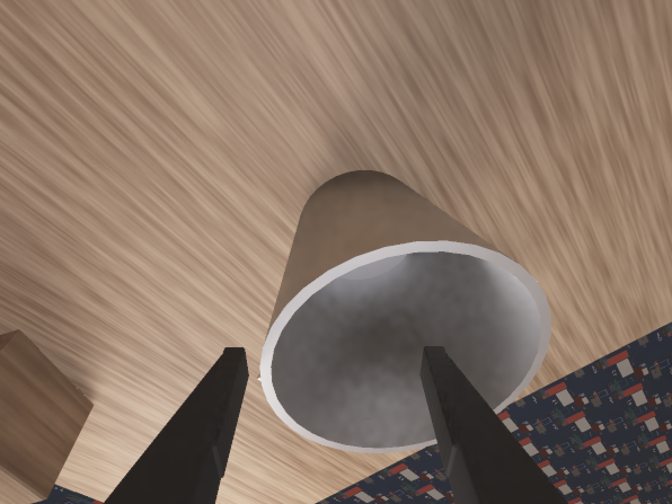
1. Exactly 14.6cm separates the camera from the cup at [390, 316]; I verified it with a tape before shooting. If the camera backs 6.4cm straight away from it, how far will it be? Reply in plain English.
That would be 21cm.
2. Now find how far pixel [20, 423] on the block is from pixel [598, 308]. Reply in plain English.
26cm
